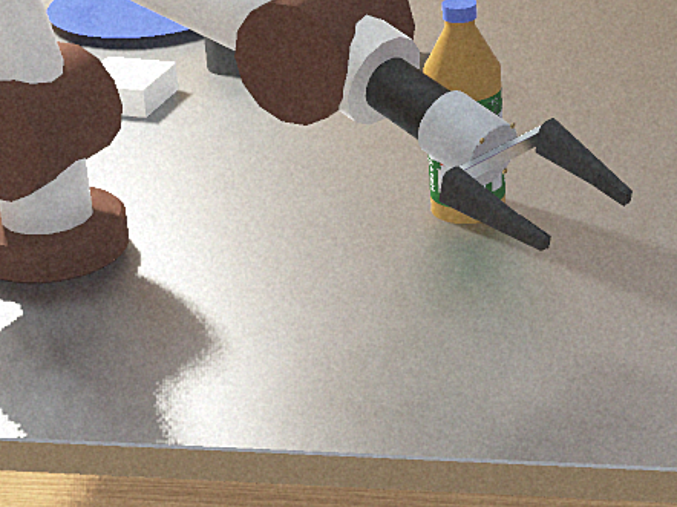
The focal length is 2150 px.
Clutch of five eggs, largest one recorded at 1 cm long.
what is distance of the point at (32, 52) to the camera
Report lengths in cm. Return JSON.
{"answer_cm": 182}
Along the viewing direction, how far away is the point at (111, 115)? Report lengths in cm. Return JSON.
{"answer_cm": 187}
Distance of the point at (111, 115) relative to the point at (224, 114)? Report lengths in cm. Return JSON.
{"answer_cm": 32}
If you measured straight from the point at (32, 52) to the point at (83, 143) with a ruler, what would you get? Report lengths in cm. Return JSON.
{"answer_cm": 9}
